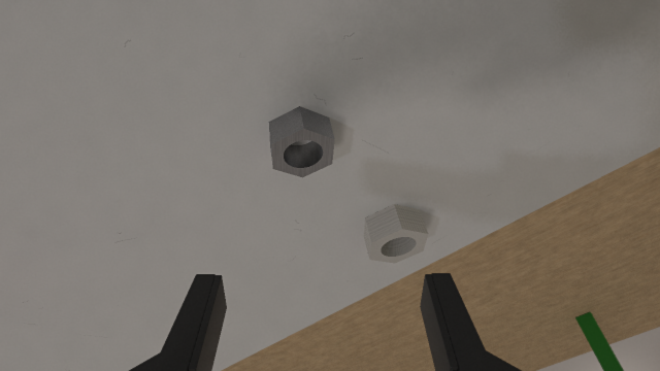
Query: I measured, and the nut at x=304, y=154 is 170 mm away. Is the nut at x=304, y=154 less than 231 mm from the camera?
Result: yes
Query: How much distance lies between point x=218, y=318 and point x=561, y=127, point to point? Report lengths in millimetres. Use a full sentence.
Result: Taking depth into account, point x=218, y=318 and point x=561, y=127 are 163 mm apart.
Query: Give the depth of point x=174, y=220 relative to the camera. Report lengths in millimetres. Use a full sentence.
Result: The distance from the camera to point x=174, y=220 is 195 mm.
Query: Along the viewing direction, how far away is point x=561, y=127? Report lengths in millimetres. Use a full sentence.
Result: The camera depth at point x=561, y=127 is 192 mm.
